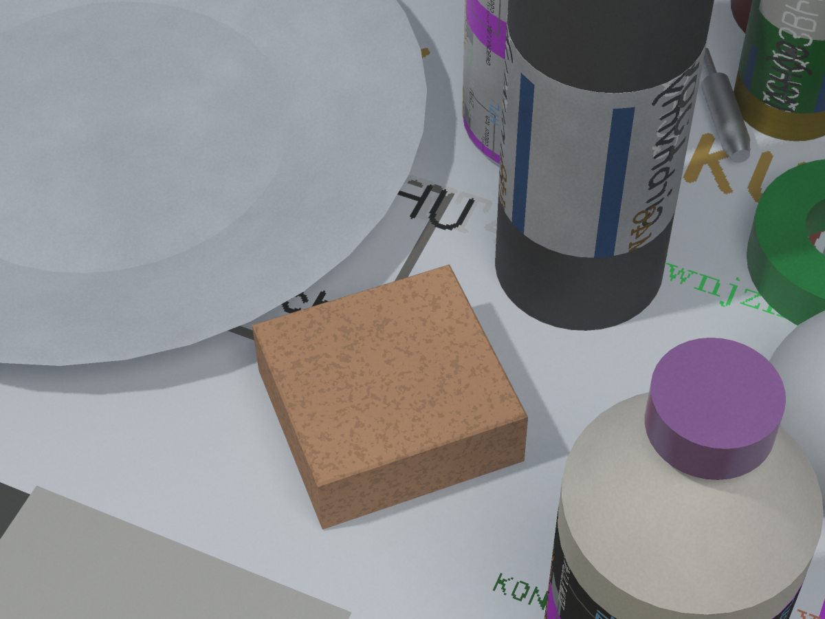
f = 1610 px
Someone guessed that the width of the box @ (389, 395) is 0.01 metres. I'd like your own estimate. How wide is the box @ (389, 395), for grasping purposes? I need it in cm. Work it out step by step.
Distance from the camera ≈ 51.5 cm
Edges: (282, 429), (497, 356)
Apparent span = sqrt((497 - 282)^2 + (429 - 356)^2) = 227 px
True span = distance from the camera * apparent span / focal length = 51.5 * 227 / 1610 = 7.3 cm
